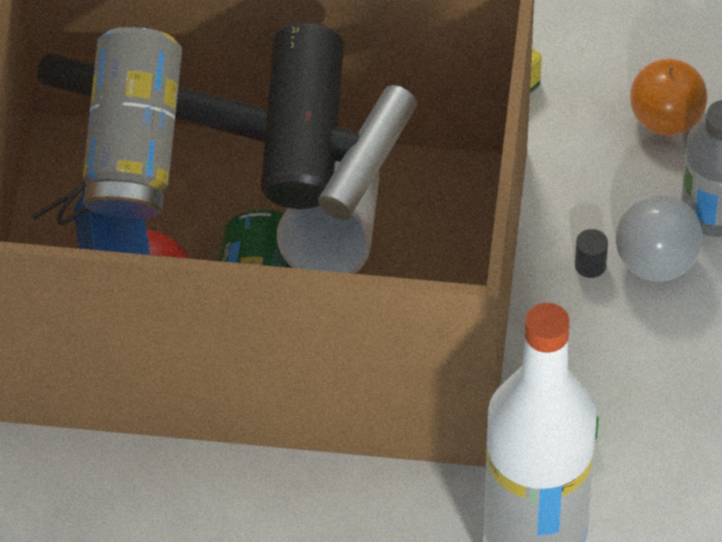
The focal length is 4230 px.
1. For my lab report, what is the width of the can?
0.05 m
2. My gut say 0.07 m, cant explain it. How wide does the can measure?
0.05 m
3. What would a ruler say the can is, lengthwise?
0.14 m
